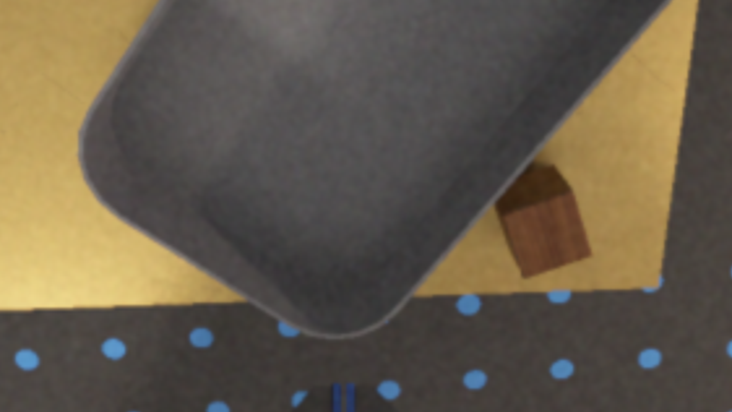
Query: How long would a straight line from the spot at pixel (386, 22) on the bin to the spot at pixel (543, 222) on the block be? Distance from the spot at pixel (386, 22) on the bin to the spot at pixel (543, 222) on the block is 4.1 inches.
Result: The answer is 4.1 inches.
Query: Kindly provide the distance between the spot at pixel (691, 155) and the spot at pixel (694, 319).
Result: 3.3 inches
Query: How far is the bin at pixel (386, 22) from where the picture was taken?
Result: 13 inches from the camera.
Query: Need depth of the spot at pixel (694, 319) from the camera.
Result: 15.6 inches.
